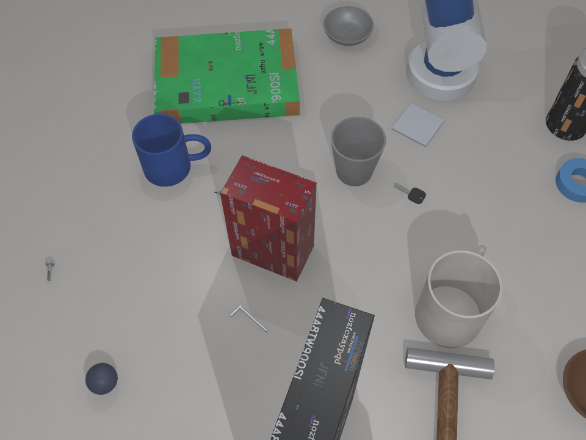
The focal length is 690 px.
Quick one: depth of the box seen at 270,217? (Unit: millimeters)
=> 835
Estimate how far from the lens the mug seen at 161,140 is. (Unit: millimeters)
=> 1057
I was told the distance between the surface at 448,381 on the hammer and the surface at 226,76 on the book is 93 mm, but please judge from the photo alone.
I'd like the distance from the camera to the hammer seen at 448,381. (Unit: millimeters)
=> 869
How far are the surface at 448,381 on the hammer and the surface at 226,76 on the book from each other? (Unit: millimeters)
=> 579
